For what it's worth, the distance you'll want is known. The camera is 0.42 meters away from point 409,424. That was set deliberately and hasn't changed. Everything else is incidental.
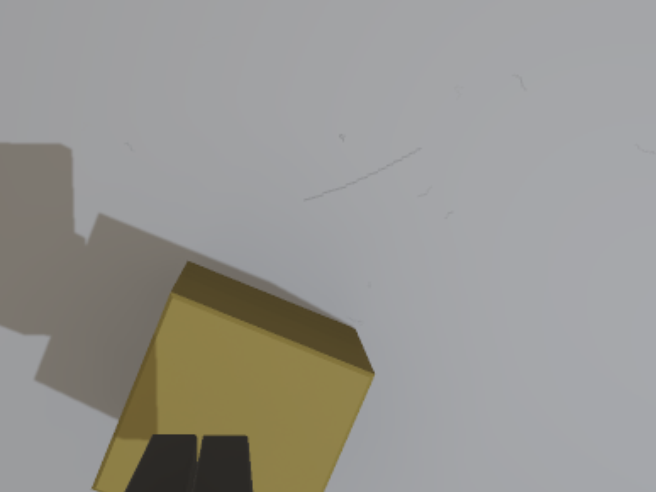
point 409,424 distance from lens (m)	0.42
